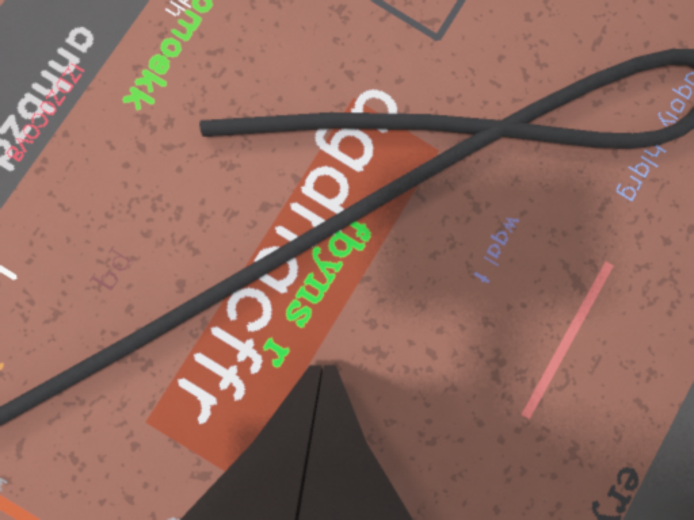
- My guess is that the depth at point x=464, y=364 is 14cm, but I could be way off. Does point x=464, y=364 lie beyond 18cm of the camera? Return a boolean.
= False
